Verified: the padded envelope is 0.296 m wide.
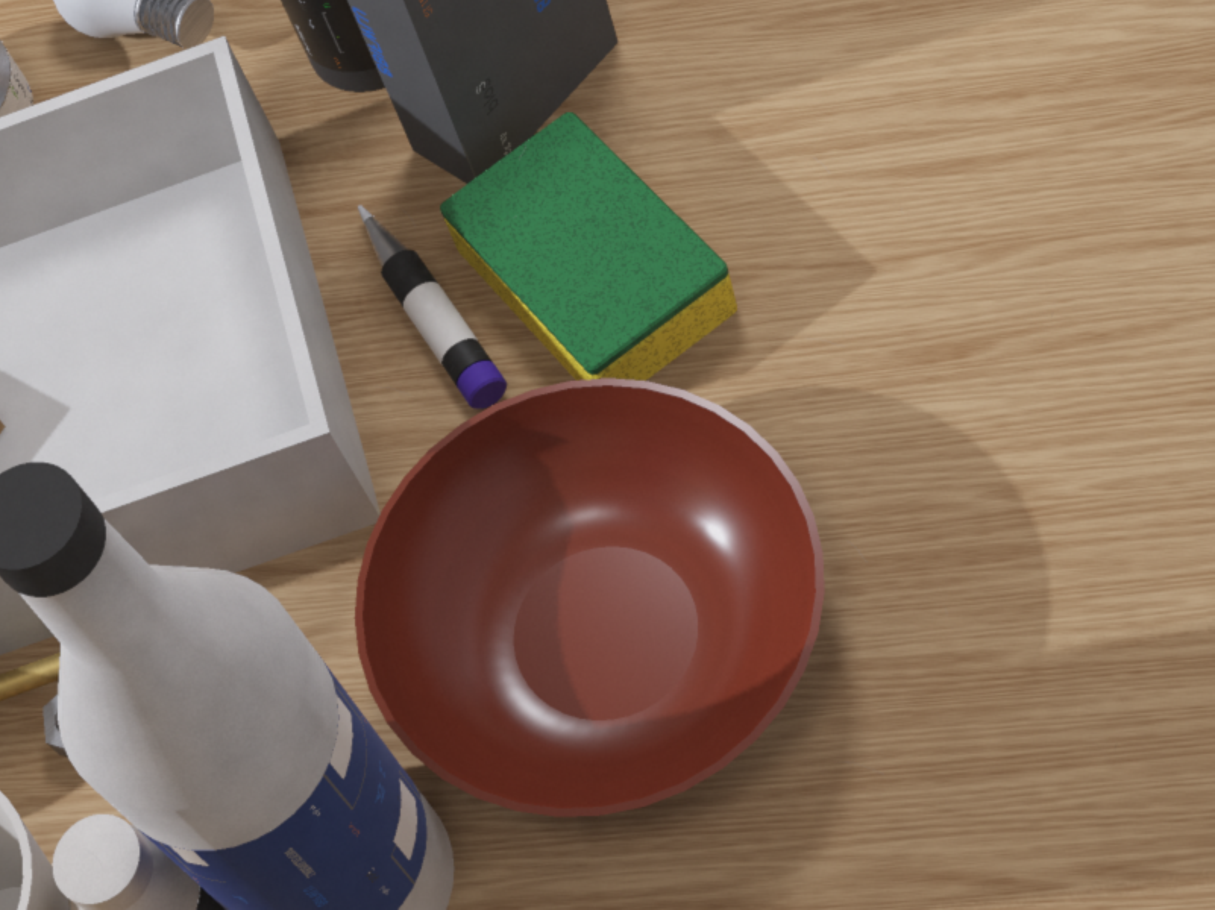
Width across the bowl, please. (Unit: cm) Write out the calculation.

Distance from the camera ≈ 80.2 cm
Edge pixels: (376, 704), (801, 491)
Span in pixels = √((801 − 376)² + (704 − 491)²) = 475 px
Focal length ≈ 2250 px
Real span = distance from the camera × span in pixels / focal length = 80.2 × 475 / 2250 = 16.9 cm
